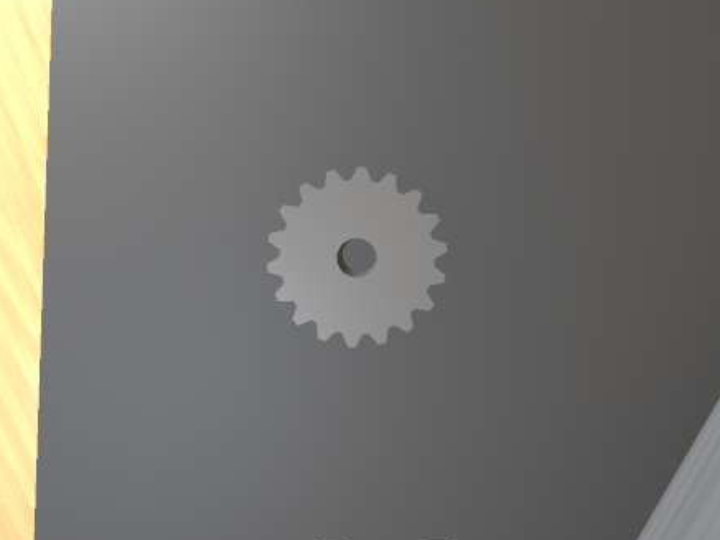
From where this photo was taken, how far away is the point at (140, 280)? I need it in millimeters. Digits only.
189
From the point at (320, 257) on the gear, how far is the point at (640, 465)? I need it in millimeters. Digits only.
120
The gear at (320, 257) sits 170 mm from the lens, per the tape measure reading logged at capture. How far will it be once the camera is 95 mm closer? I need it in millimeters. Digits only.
75
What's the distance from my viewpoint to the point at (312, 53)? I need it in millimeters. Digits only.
190
